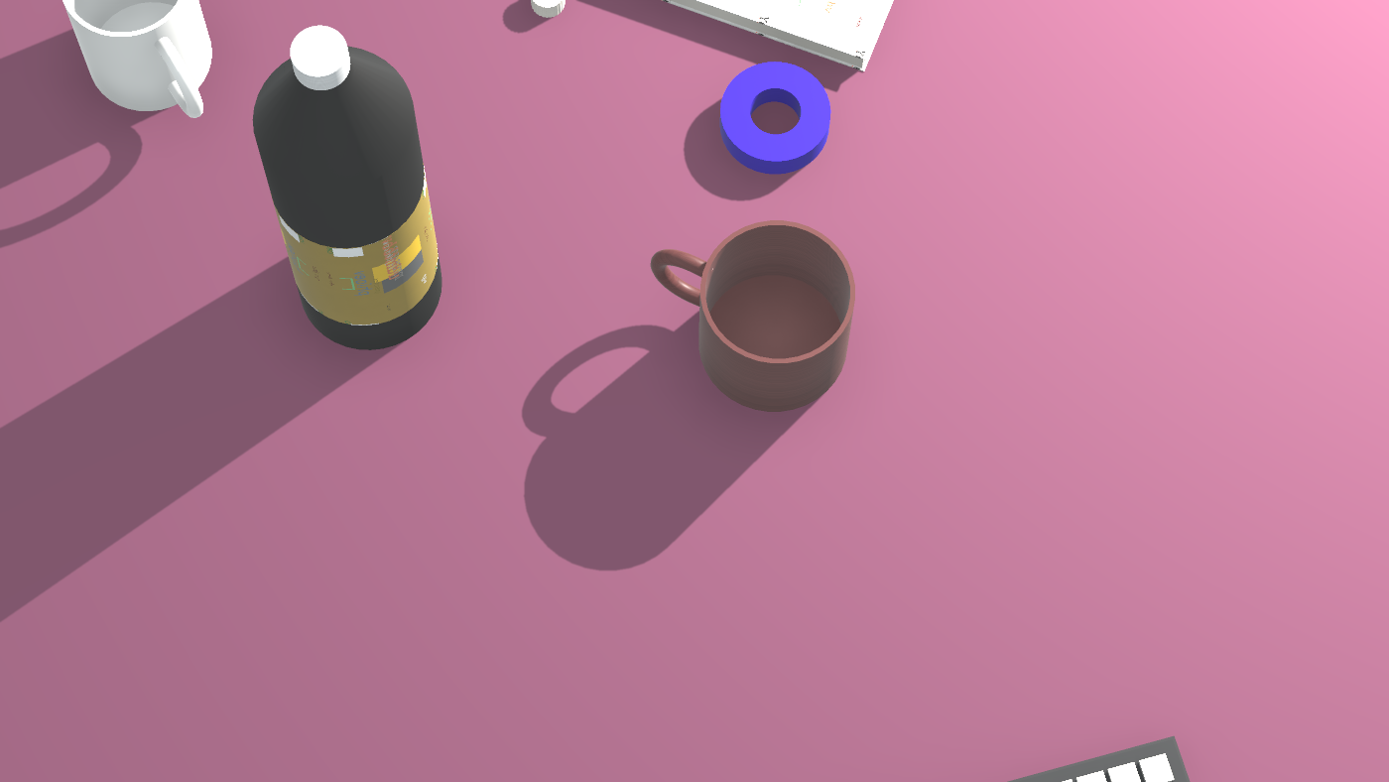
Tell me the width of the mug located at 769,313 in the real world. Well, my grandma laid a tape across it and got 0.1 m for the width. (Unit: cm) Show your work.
Real size = 10.0 cm (as stated)
No estimate is needed, so the answer is 10.0 cm.
